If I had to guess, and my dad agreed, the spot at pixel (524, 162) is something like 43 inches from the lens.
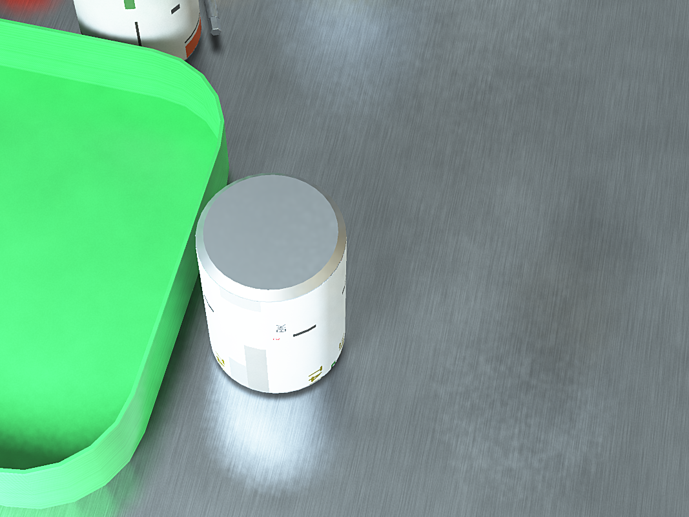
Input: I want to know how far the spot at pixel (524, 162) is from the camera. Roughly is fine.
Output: ~34 inches.
